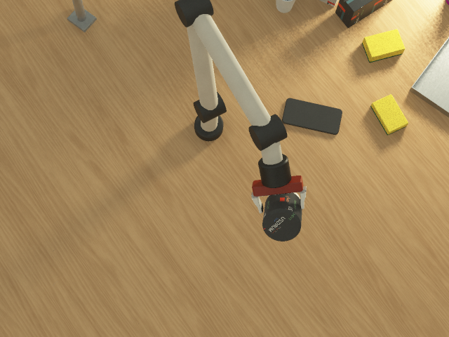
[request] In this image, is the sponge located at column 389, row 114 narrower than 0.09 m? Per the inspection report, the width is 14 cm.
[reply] No.
